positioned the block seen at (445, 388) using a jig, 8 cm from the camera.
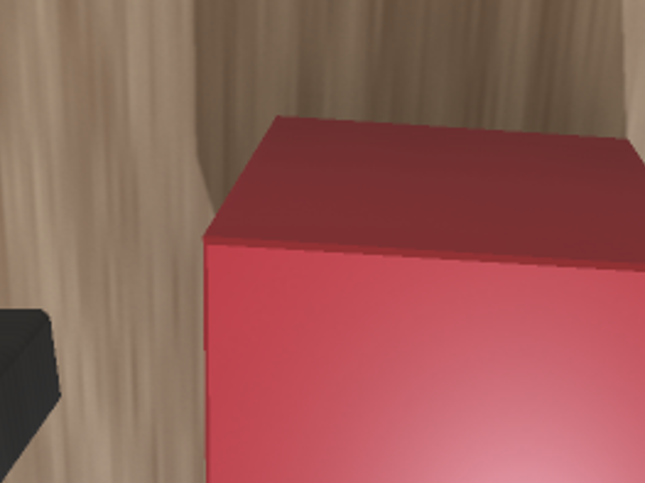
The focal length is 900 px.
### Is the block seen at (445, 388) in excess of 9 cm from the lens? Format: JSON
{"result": false}

